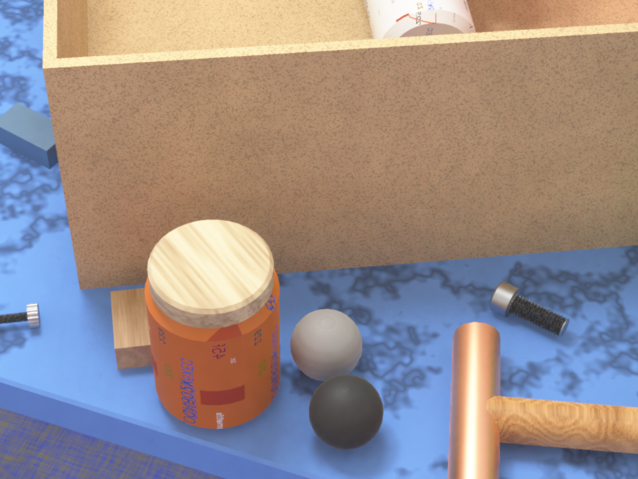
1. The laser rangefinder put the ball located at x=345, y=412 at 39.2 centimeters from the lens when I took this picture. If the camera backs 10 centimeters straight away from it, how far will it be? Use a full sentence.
That comes to 49.2 centimeters.
